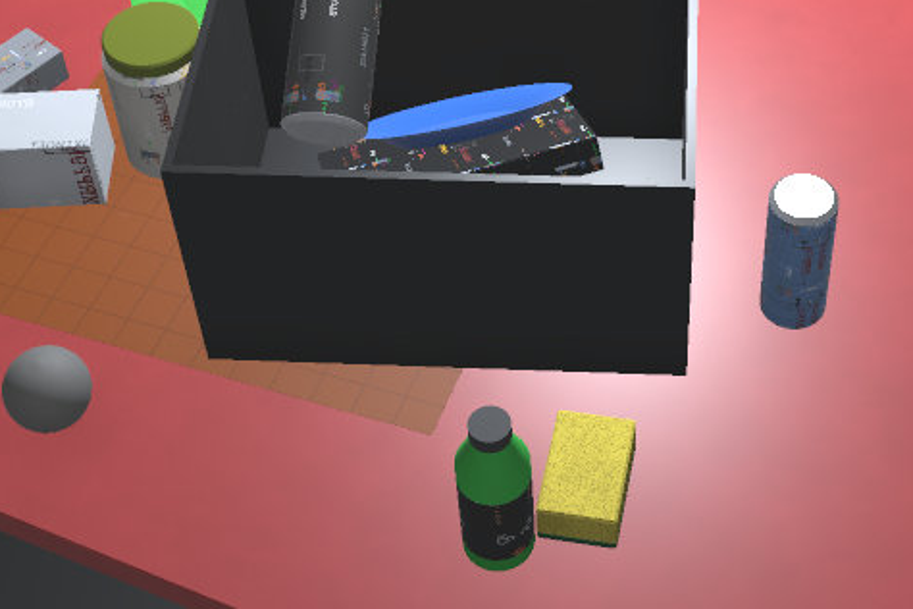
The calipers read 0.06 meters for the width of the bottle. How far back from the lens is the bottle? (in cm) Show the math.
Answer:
True size = 6.0 cm (from the question)
Edge pixels: (458, 491), (531, 486)
Apparent size = sqrt((531 - 458)^2 + (491 - 486)^2) = 73 px
Focal length: about 1890 px
Distance = focal length * true size / apparent size = 1890 * 6.0 / 73 = 155.3 cm
